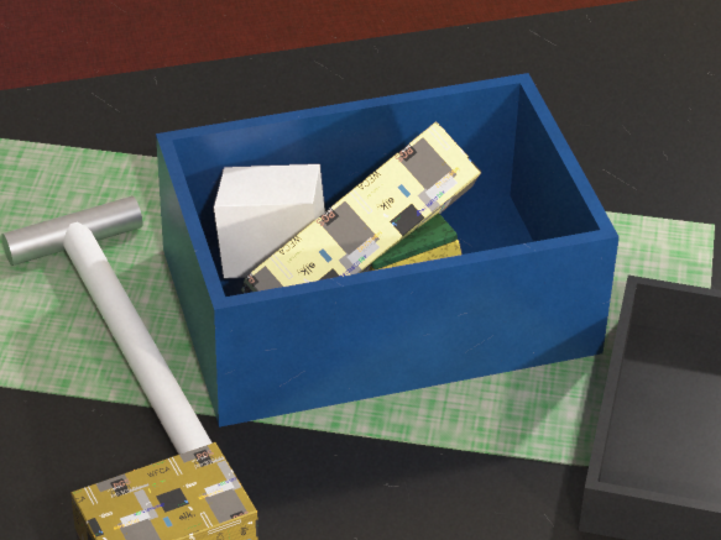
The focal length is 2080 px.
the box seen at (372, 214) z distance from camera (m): 1.53
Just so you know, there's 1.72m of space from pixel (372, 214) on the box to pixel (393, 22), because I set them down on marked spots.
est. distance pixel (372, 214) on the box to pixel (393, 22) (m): 1.72
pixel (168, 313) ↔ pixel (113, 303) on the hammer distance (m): 0.05
